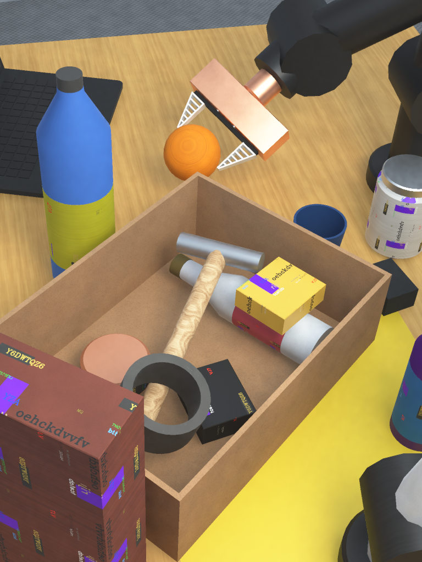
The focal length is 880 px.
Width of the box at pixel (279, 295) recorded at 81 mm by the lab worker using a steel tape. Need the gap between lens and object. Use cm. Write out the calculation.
True size = 8.1 cm (as stated)
Edges: (252, 277), (308, 312)
Size in pixels = √((308 − 252)² + (312 − 277)²) = 66 px
Depth = focal length × true size / size in pixels = 880 × 8.1 / 66 = 108.0 cm
